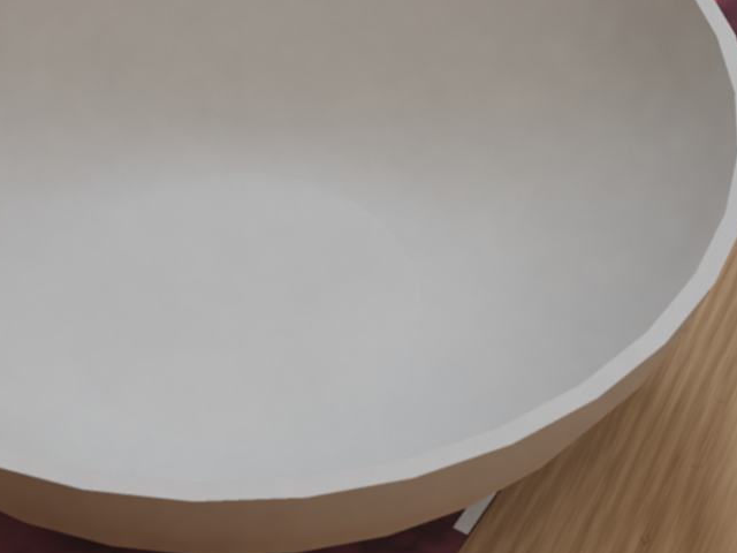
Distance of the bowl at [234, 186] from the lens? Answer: 332mm.
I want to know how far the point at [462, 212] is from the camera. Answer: 325mm.
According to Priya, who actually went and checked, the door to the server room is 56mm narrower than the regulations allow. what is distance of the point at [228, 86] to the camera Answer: 341mm.
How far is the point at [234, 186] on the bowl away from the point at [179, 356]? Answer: 43mm.
